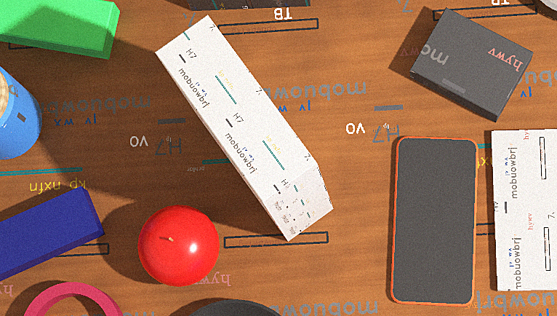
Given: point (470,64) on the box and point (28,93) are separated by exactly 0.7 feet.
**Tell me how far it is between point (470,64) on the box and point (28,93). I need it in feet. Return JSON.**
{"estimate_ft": 0.7}

